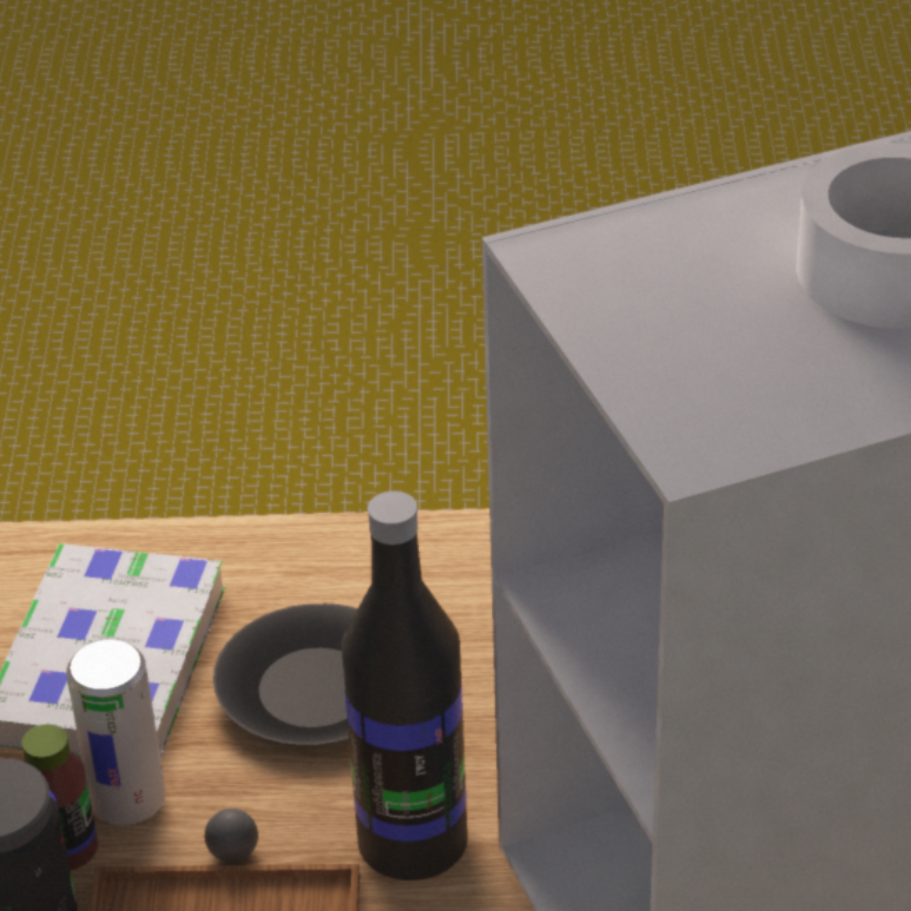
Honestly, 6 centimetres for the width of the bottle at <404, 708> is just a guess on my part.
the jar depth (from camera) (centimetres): 161
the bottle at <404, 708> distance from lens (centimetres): 161
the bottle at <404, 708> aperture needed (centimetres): 7
